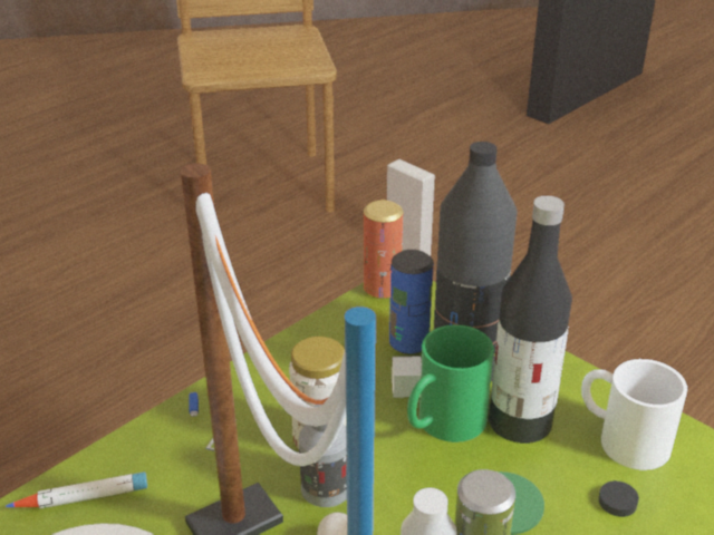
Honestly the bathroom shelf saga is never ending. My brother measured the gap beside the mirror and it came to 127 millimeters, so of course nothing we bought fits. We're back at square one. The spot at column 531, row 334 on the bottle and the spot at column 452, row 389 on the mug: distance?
113 millimeters
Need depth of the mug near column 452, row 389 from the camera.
1049 millimeters
